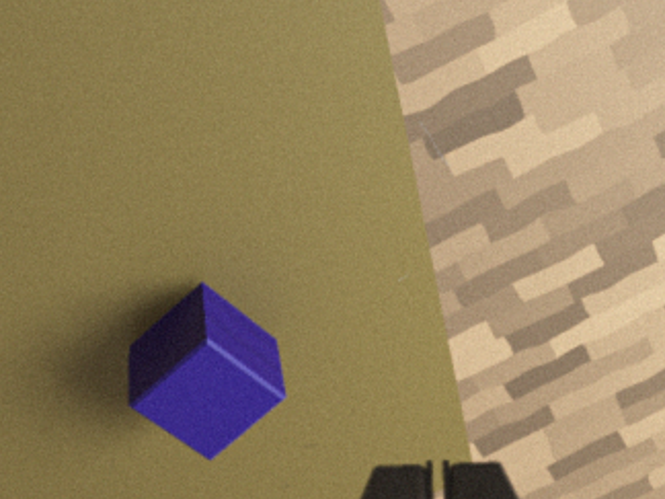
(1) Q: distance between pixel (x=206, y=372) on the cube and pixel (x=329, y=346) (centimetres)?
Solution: 6.7
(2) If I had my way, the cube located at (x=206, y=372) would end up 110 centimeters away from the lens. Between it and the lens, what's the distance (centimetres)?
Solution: 43.1
